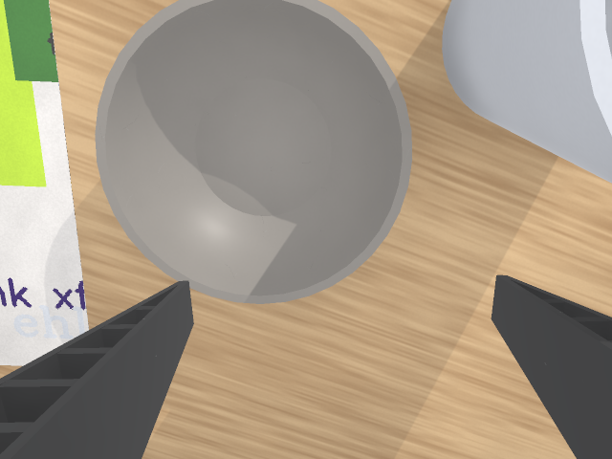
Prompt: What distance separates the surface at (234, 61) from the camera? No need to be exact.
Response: Approx. 0.14 m.

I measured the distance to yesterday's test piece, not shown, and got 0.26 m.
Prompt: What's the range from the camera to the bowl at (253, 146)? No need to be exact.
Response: Approx. 0.15 m.

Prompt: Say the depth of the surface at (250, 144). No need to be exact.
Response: Approx. 0.15 m.

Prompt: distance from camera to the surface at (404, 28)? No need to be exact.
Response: Approx. 0.15 m.

